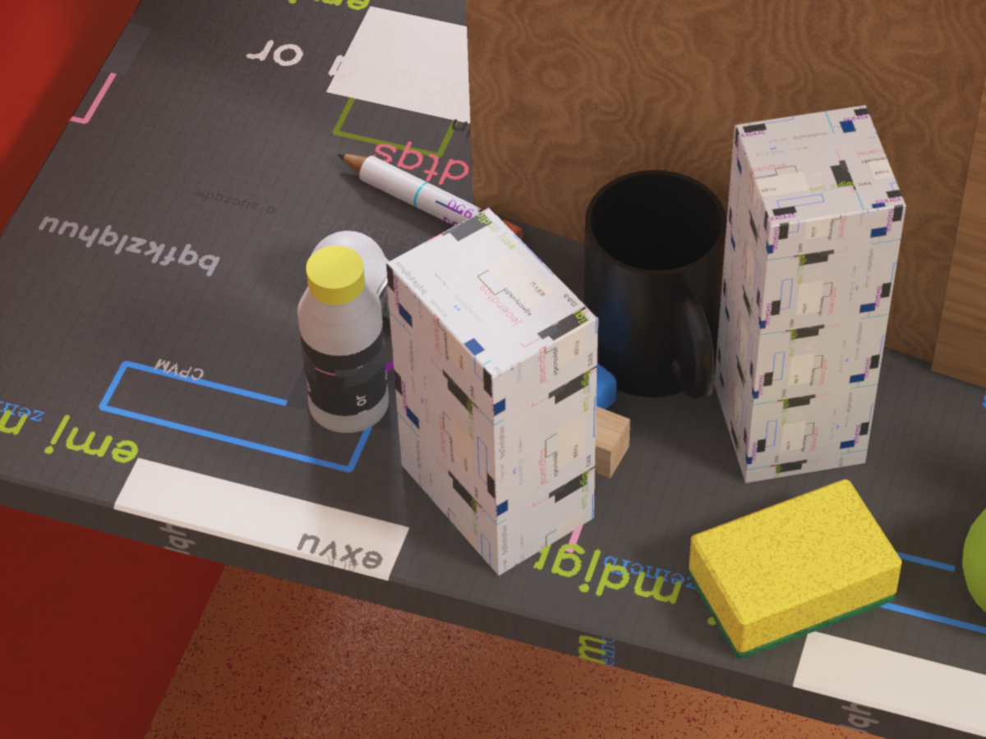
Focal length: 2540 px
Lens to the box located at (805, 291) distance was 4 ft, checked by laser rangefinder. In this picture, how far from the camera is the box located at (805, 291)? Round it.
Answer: 4 ft
